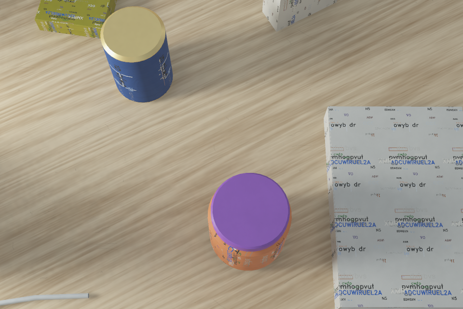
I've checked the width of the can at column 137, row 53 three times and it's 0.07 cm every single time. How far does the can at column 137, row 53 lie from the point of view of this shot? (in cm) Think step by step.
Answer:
0.07 cm can't be right, so I'll go by the picture.
Actual size ≈ 7.2 cm
Edge pixels: (109, 64), (167, 44)
Size in pixels = sqrt((167 - 109)^2 + (64 - 44)^2) = 61 px
Focal length ≈ 620 px
Depth = focal length * actual size / size in pixels = 620 * 7.2 / 61 = 73.2 cm
